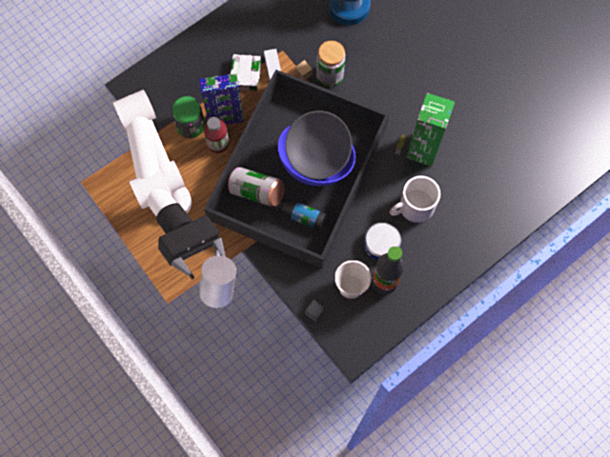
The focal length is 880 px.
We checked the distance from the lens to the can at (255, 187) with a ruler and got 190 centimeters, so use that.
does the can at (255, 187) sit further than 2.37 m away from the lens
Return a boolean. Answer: False
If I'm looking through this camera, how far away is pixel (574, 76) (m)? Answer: 2.09 m.
